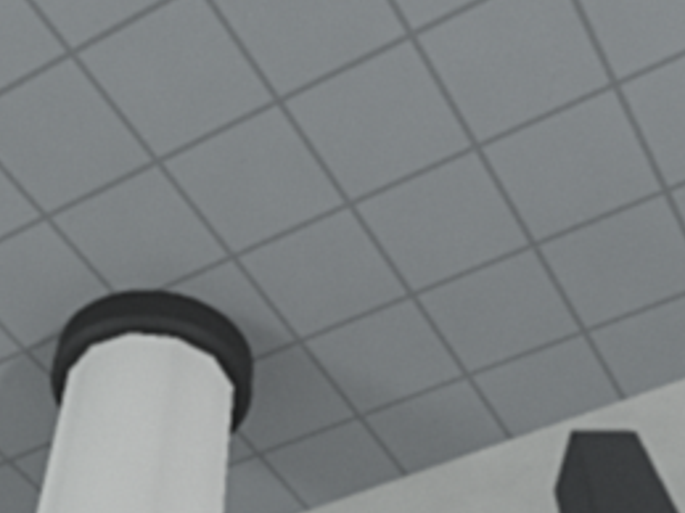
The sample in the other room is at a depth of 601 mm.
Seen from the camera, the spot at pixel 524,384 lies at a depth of 553 mm.
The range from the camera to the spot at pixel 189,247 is 500 mm.
